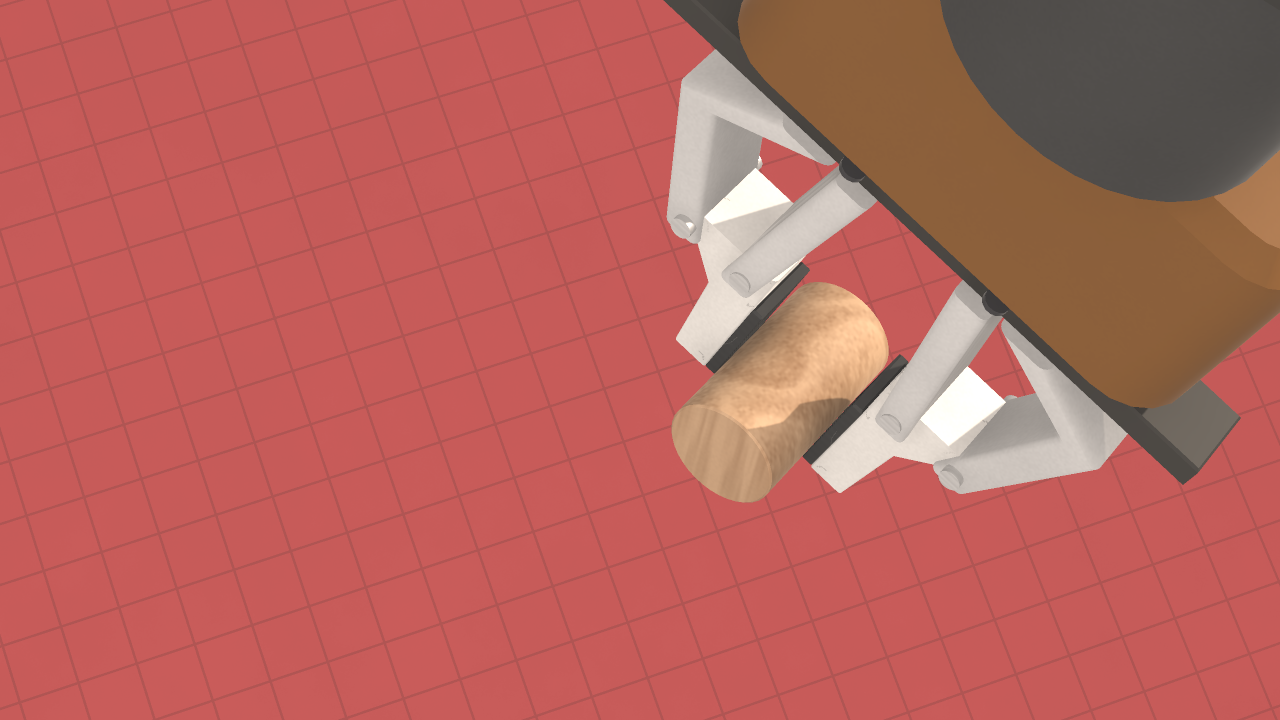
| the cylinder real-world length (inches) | 2 |
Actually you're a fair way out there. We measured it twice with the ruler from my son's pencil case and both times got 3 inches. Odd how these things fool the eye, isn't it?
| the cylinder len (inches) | 3 |
